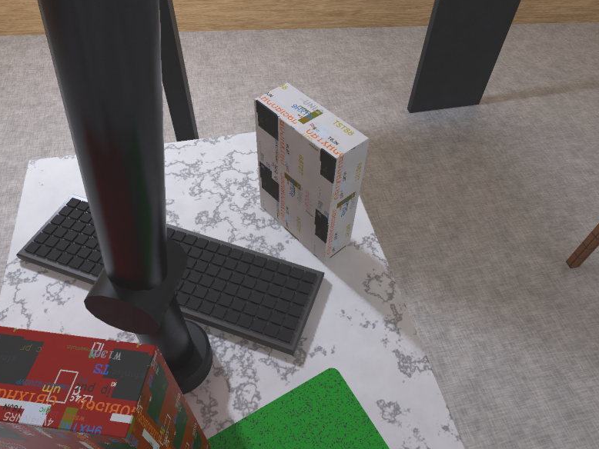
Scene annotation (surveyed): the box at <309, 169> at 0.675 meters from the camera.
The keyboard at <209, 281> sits 0.754 meters from the camera.
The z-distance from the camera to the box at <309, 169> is 0.675 meters.
